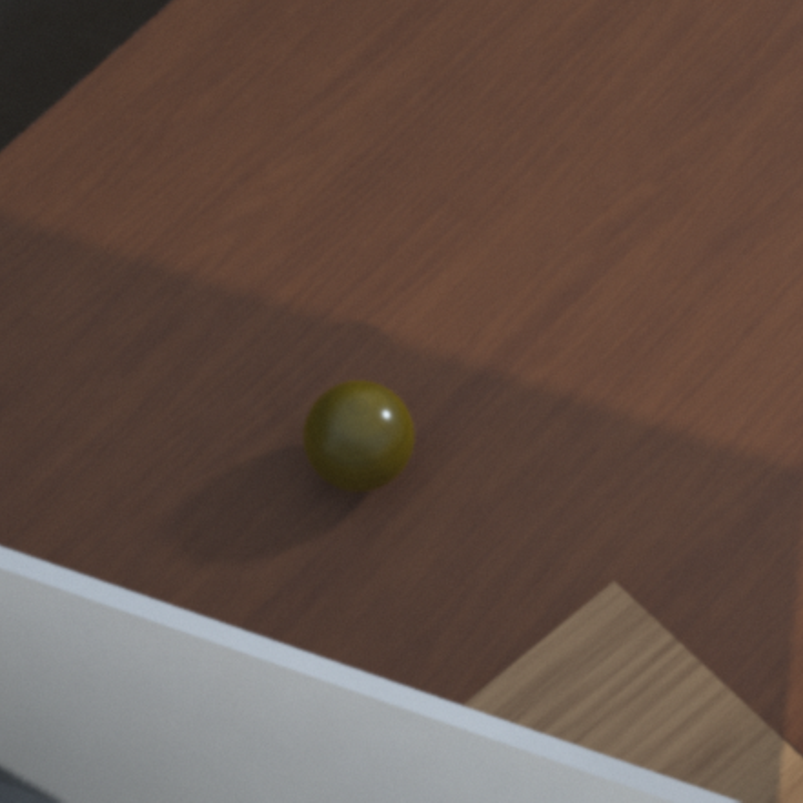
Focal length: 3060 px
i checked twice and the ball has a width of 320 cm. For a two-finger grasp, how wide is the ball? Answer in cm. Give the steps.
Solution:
320 cm can't be right, so I'll go by the picture.
Depth ≈ 116.5 cm
Endpoints: (304, 436), (412, 436)
Apparent size = 412 - 304 = 108 px
Physical size = depth × apparent size / focal length = 116.5 × 108 / 3060 = 4.1 cm
